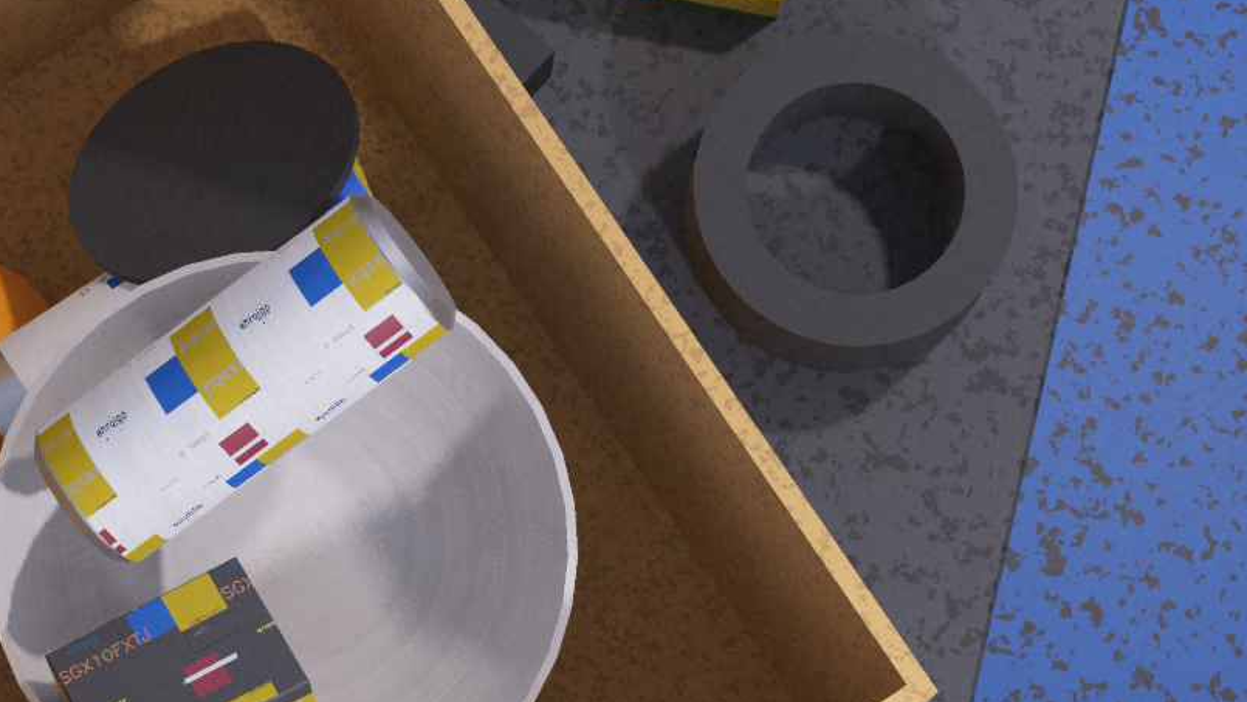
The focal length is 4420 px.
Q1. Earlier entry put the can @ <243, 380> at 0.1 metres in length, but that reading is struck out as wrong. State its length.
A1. It comes to about 0.14 metres.

